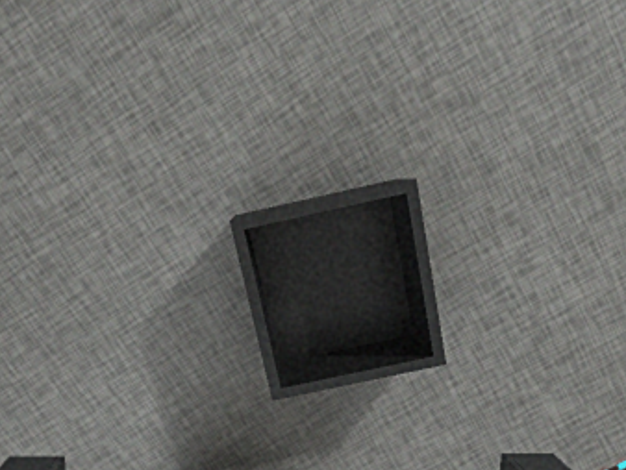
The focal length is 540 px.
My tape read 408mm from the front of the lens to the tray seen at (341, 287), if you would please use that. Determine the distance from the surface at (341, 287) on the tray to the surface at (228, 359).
Straight line: 105mm.
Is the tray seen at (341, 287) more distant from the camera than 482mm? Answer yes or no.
No.
